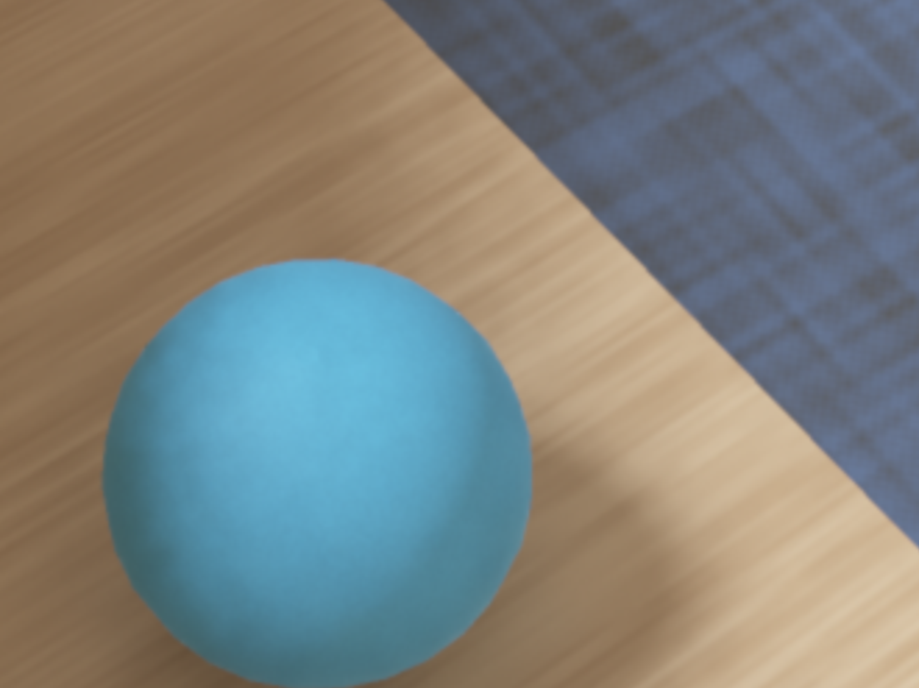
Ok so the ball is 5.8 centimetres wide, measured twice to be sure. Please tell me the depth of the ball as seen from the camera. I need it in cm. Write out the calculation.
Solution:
Actual size = 5.8 cm, as given
Edges: (104, 473), (530, 473)
Size in pixels = 530 − 104 = 426 px
Focal length ≈ 2630 px
Distance from the camera = focal length × actual size ÷ size in pixels = 2630 × 5.8 ÷ 426 = 35.8 cm
